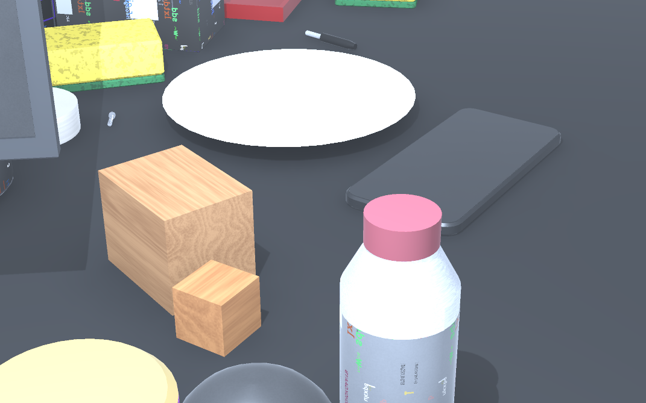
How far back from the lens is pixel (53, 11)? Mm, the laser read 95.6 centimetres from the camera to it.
95.6 centimetres
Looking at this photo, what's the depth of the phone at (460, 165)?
About 69.3 centimetres
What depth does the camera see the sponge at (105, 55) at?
About 82.1 centimetres
